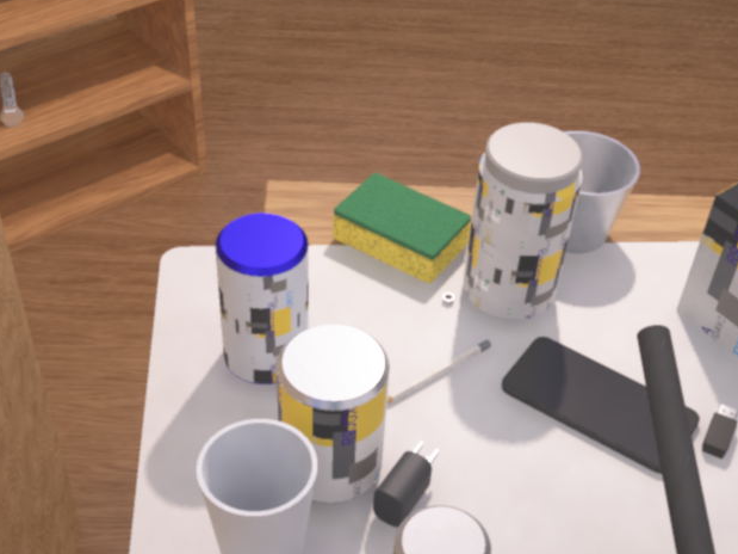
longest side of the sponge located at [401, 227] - 11 cm
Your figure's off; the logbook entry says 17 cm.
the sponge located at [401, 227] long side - 17 cm
